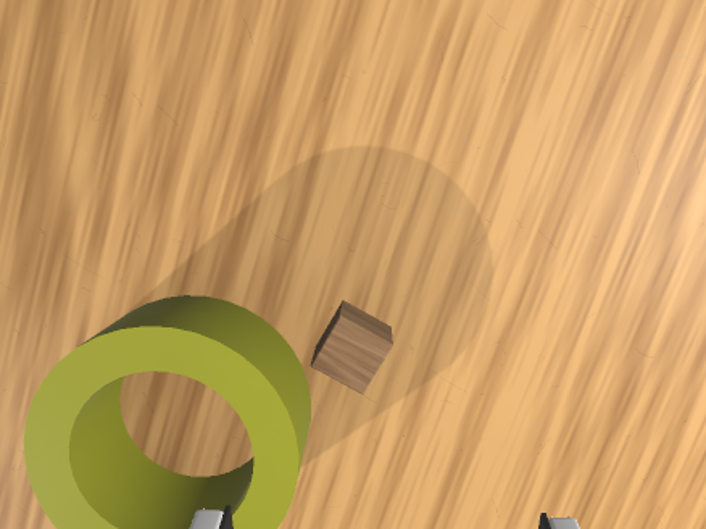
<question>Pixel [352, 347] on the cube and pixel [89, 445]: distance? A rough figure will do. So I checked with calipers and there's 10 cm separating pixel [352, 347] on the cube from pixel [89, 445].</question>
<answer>10 cm</answer>
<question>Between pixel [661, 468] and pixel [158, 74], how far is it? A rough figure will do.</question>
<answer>25 cm</answer>
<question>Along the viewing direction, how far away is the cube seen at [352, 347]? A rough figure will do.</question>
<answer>20 cm</answer>
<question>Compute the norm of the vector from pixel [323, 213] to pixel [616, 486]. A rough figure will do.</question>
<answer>16 cm</answer>
